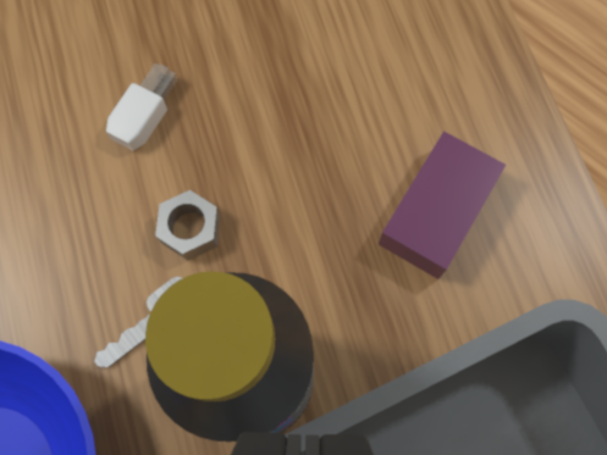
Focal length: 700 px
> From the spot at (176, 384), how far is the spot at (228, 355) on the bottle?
1.4 cm
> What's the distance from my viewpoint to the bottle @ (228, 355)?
16.4 cm
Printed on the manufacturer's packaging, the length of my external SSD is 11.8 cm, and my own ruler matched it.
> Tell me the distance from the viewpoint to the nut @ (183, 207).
31.9 cm
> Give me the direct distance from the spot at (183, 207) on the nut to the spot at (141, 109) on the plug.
5.2 cm
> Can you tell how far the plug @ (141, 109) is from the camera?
32.7 cm
